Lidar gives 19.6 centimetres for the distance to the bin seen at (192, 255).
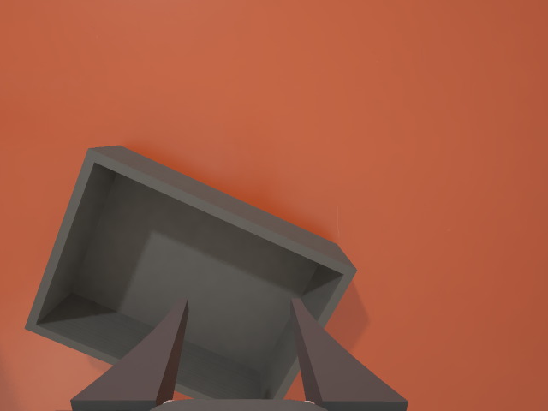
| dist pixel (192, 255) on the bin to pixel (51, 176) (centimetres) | 9.3 |
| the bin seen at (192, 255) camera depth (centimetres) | 19.6 |
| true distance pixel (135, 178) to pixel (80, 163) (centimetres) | 5.9 |
